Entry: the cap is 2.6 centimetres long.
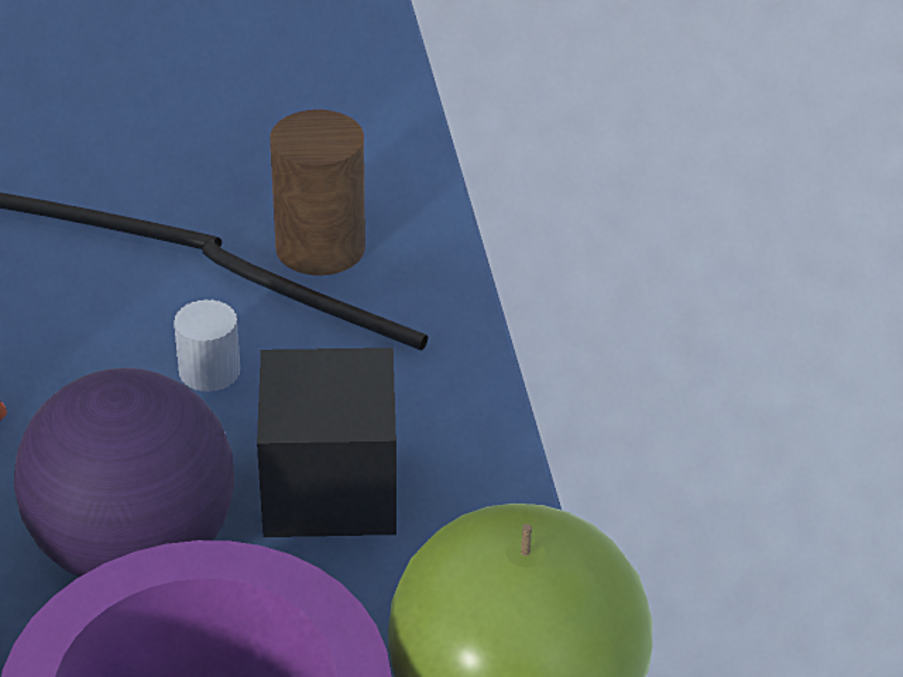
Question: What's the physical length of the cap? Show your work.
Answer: Real size ≈ 2.6 cm (as stated)
So the length is 2.6 cm.
